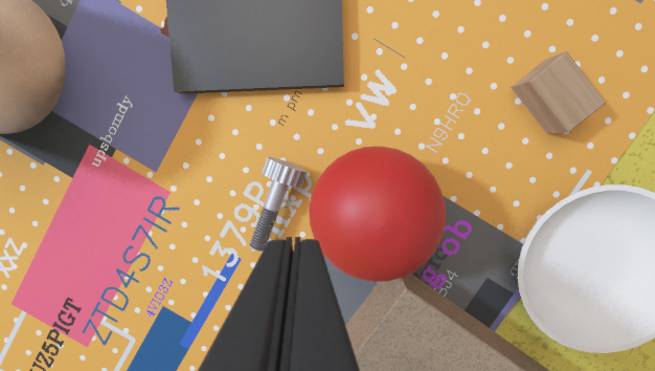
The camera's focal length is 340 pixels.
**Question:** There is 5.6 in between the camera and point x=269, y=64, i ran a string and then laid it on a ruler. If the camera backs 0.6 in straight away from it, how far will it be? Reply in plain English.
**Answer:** Going by the figure you gave, it's 6.2 in.

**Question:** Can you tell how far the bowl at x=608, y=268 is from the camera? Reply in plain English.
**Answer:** The depth is 6 in.

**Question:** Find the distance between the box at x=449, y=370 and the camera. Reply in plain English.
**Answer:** That's 5.3 in.

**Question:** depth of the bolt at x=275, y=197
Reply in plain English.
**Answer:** The camera is 5.7 in from the bolt at x=275, y=197.

